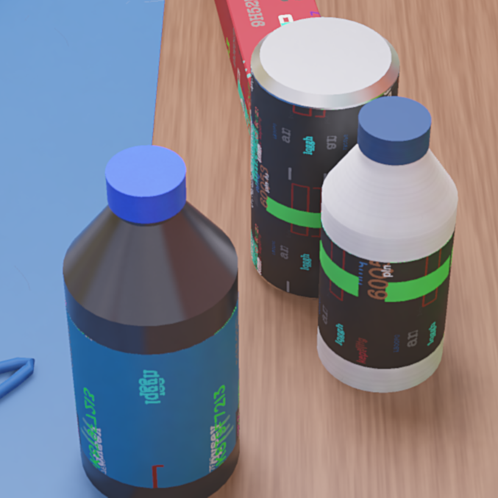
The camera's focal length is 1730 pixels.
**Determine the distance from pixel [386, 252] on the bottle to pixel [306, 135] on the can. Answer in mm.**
68

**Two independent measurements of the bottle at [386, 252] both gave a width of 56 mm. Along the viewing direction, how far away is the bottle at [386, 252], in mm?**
720

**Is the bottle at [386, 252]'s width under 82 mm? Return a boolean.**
true

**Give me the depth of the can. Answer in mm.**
751

